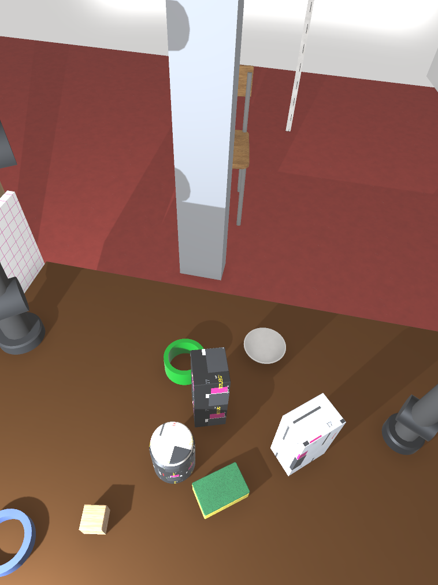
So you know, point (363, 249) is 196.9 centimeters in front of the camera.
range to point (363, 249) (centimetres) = 196.9
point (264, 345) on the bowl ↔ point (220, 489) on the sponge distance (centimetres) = 27.8
